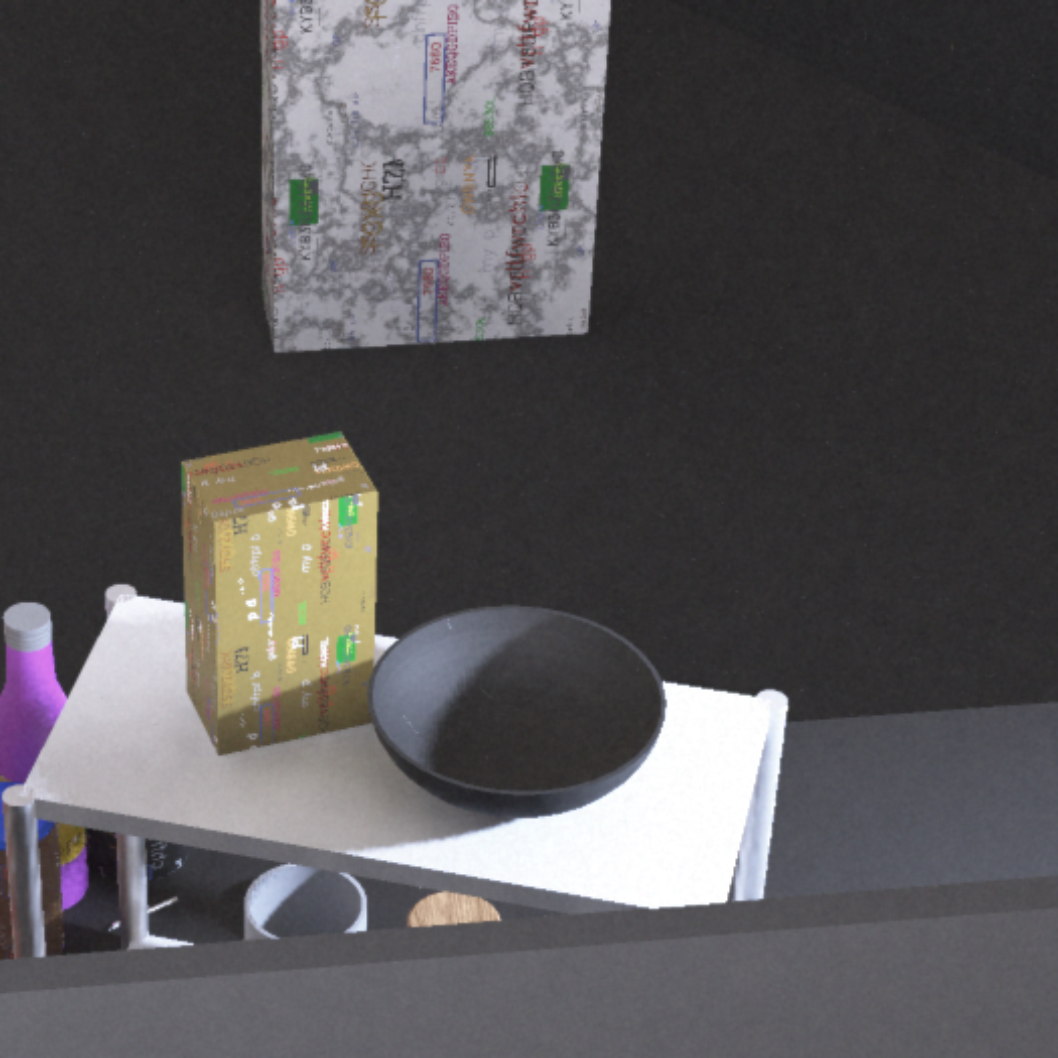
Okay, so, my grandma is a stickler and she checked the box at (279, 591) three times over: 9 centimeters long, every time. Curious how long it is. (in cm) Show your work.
True size = 9.0 cm (as stated)
There's nothing to calculate: the length is 9.0 cm.
